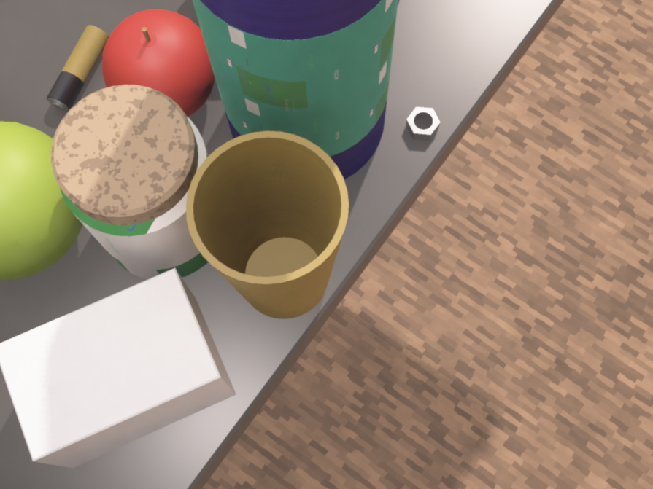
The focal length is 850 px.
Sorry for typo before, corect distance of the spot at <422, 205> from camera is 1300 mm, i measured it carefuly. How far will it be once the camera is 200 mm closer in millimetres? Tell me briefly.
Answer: It works out to 1100 mm.
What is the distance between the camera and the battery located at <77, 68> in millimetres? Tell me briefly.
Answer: It's 480 mm away.
